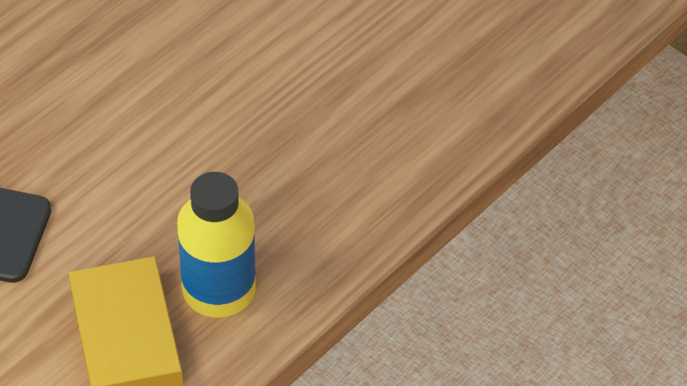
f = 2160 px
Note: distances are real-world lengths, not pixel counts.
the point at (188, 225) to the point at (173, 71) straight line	0.21 metres.
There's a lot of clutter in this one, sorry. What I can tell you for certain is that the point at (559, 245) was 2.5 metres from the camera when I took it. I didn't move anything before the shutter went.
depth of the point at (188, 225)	1.37 metres.
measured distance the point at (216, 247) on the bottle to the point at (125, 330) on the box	0.09 metres.
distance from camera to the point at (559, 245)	2.5 metres.
